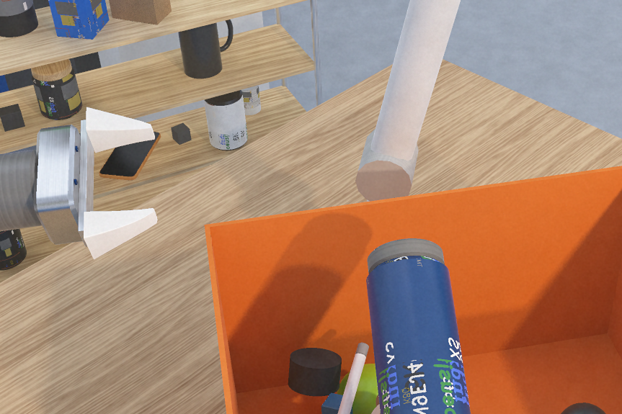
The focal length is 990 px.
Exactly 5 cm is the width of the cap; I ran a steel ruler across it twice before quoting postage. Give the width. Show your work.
Physical span: about 5.0 cm (your figure)
There's nothing to calculate: the width is 5.0 cm.
